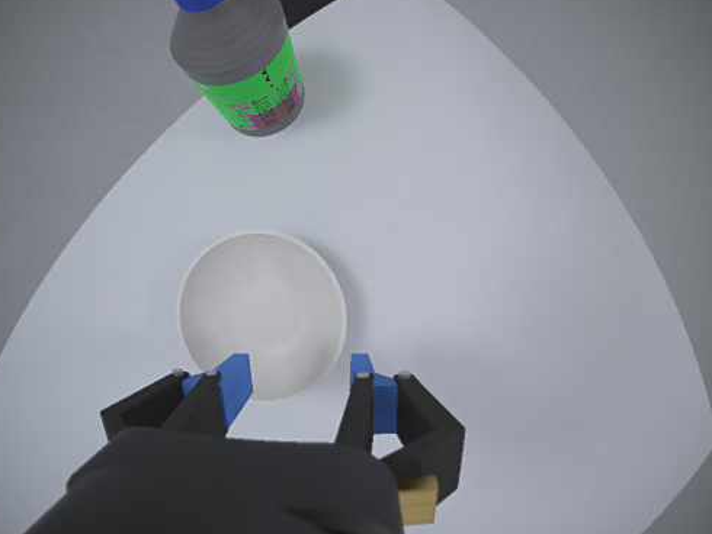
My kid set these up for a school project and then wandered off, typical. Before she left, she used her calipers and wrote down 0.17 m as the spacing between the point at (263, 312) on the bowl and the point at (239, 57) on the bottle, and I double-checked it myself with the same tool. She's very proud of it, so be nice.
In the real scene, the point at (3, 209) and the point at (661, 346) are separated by 1.9 m, point to point.
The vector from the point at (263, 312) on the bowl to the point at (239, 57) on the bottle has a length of 0.17 m.
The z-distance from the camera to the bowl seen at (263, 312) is 0.25 m.
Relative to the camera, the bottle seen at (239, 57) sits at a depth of 0.15 m.
